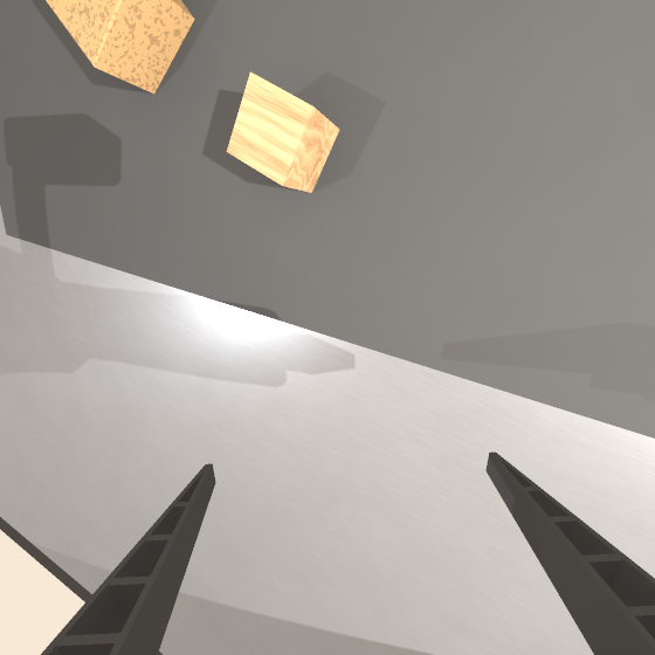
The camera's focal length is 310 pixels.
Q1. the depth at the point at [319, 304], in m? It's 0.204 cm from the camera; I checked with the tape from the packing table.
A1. That 0.204 cm doesn't fit this picture. I'd estimate 0.204 metres.

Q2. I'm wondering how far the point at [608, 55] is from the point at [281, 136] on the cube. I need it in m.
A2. 0.139 metres

